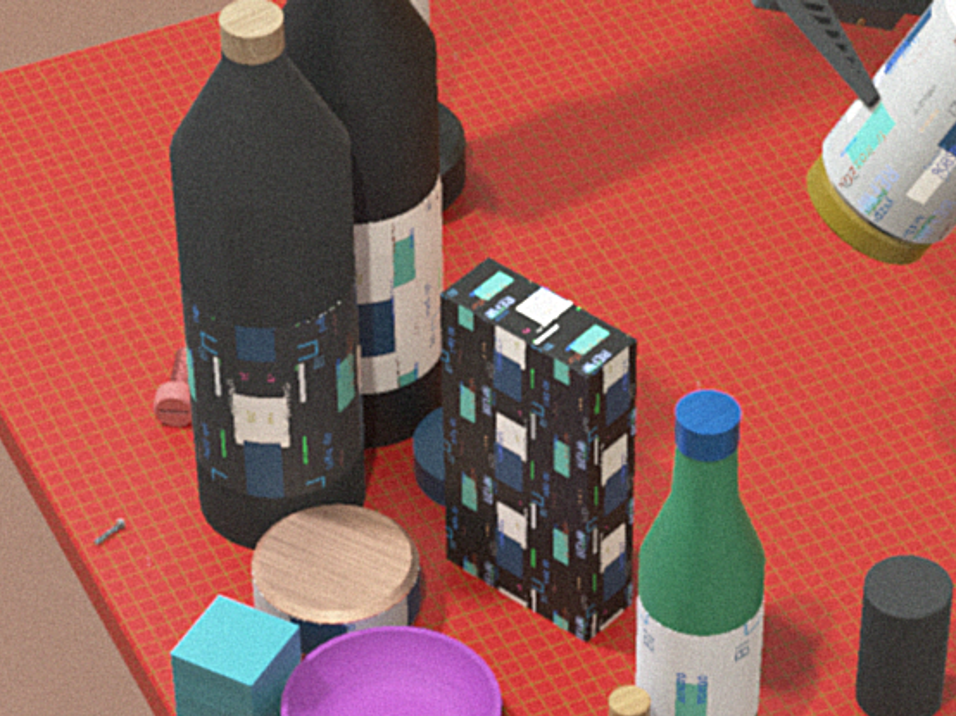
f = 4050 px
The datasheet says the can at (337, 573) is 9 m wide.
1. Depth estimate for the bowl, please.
203 centimetres
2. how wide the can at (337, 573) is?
About 9 centimetres, going by the photo. Is 9 m a typo?
